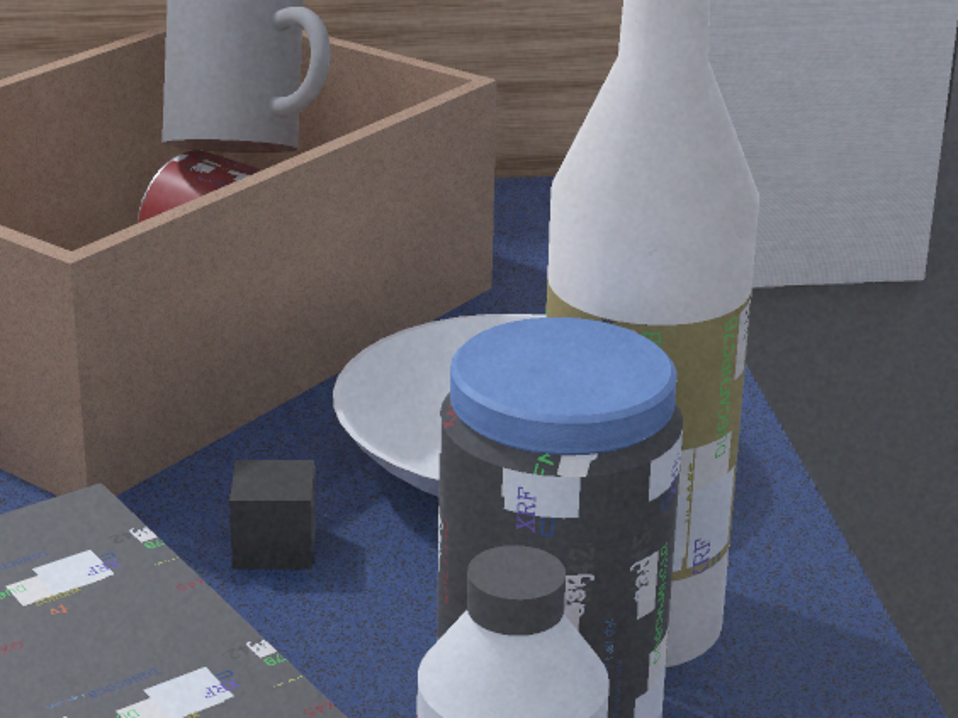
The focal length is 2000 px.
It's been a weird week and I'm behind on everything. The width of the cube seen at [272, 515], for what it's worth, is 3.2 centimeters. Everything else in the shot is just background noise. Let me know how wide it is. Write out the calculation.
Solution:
Physical size = 3.2 cm (as stated)
So the width is 3.2 cm.
